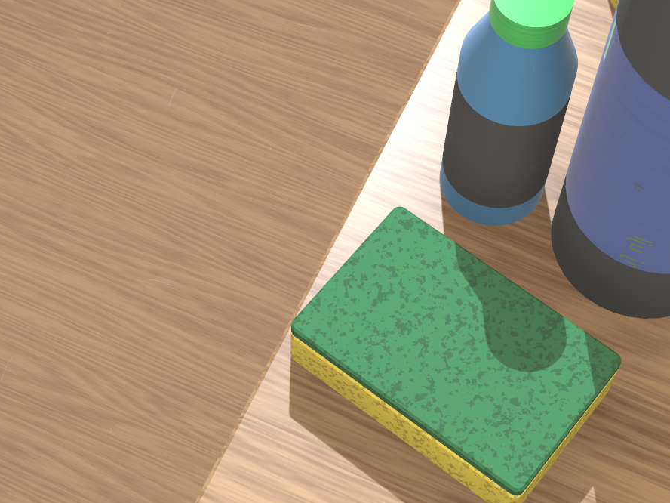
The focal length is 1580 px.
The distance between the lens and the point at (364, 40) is 186.2 centimeters.
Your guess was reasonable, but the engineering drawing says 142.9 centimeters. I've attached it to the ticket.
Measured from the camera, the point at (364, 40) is 142.9 centimeters away.
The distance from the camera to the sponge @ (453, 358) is 47.4 centimeters.
